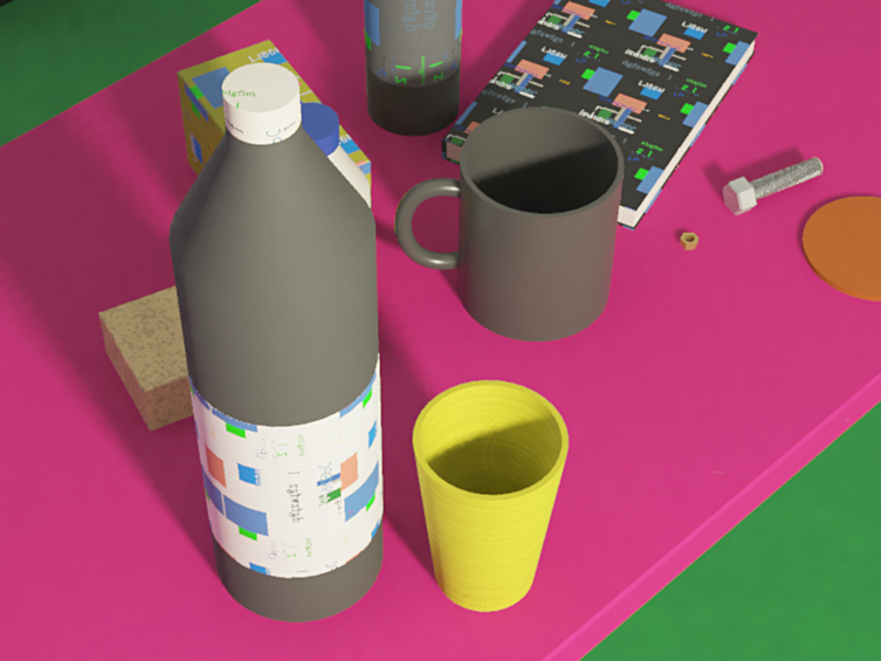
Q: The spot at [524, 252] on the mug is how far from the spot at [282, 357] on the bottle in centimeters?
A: 26 cm
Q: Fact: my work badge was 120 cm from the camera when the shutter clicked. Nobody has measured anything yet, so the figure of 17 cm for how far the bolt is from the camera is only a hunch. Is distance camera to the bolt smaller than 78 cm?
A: No
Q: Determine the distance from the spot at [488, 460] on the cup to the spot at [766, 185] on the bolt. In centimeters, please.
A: 31 cm
